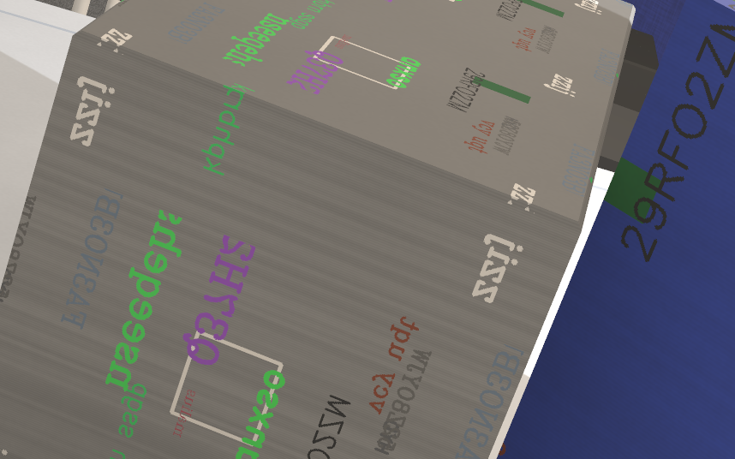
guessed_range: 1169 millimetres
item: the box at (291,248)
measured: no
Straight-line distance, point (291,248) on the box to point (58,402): 41 millimetres.
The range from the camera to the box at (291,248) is 245 millimetres.
